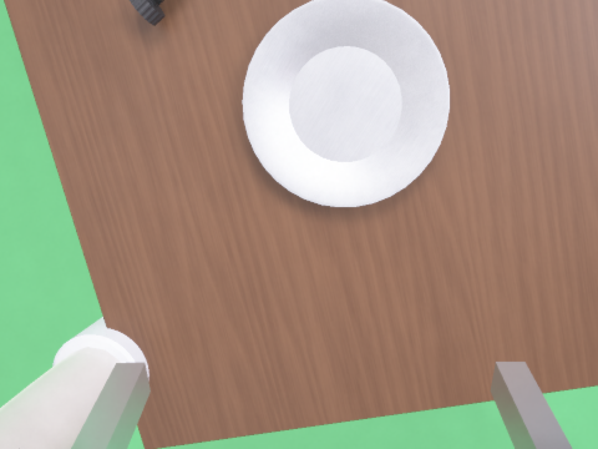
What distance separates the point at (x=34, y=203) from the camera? 121.2 cm, roughly.
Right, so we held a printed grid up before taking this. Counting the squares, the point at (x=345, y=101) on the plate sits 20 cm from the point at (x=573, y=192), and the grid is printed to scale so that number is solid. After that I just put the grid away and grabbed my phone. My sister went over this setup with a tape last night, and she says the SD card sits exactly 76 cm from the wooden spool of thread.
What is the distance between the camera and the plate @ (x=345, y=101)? It's 41.8 cm away.
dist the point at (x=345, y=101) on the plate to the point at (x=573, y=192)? I'll go with the given 20 cm.
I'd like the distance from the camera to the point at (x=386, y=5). The depth is 38.7 cm.
